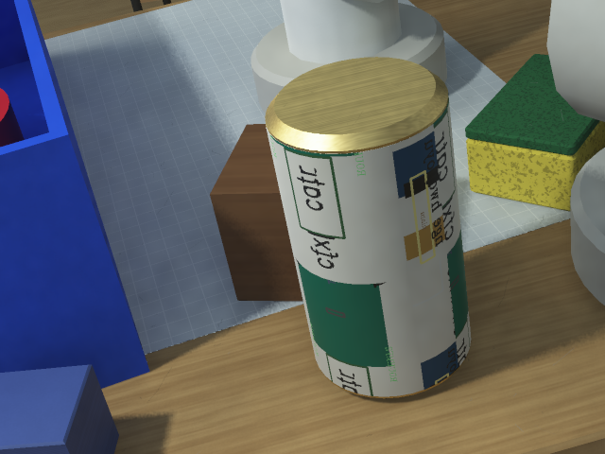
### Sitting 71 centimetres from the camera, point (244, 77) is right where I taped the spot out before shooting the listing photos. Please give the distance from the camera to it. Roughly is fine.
Depth: 71 centimetres.

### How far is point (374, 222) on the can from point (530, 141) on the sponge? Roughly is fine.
16 centimetres

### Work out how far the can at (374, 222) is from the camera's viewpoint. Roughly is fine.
That's 36 centimetres.

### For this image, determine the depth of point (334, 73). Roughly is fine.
It's 39 centimetres away.

